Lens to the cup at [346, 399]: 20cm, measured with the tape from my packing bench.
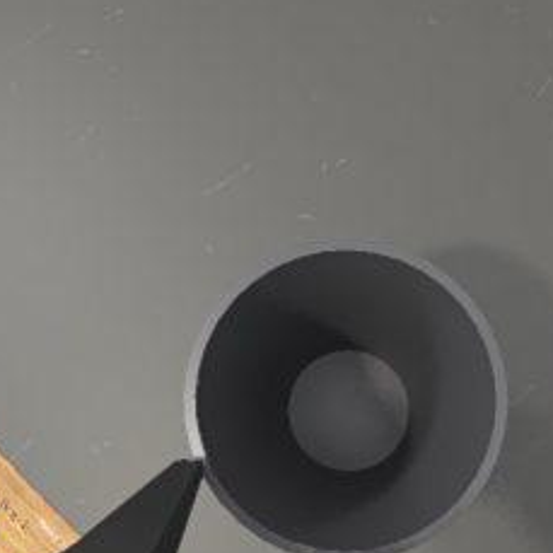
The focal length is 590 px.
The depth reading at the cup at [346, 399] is 20cm.
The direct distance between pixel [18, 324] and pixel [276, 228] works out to 11.2cm.
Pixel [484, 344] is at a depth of 11.5cm.
